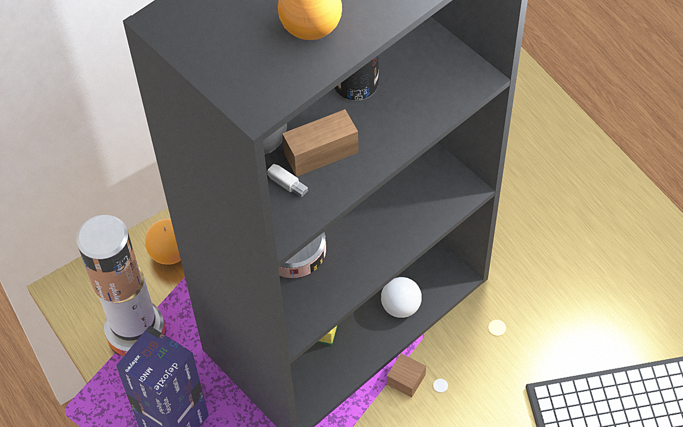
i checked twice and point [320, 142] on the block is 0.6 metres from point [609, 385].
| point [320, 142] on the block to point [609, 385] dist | 0.6 metres. |
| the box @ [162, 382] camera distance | 1.6 metres. |
